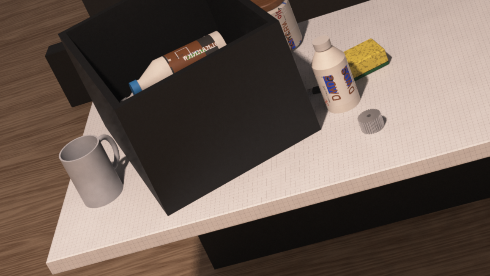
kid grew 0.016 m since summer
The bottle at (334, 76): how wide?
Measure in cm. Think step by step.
Distance from the camera ≈ 176.5 cm
Edges: (316, 80), (349, 68)
Span in the image = √((349 - 316)² + (80 - 68)²) = 35 px
Focal length ≈ 1040 px
True span = distance from the camera · span in the image / focal length = 176.5 · 35 / 1040 = 5.9 cm
